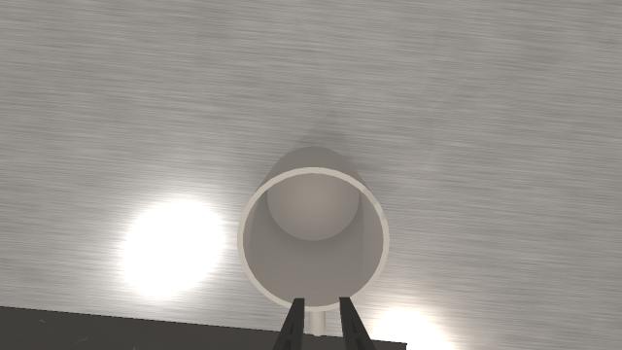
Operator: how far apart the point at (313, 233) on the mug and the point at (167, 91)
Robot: Straight-line distance, the point at (313, 233) on the mug to the point at (167, 91): 15.5 centimetres.
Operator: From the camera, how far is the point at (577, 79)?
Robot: The camera is separated from the point at (577, 79) by 25.9 centimetres.
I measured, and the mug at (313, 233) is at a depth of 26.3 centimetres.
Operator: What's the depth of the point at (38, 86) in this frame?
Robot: Relative to the camera, the point at (38, 86) sits at a depth of 24.9 centimetres.
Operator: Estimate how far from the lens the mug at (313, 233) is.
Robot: The scene depth at the mug at (313, 233) is 26.3 centimetres.
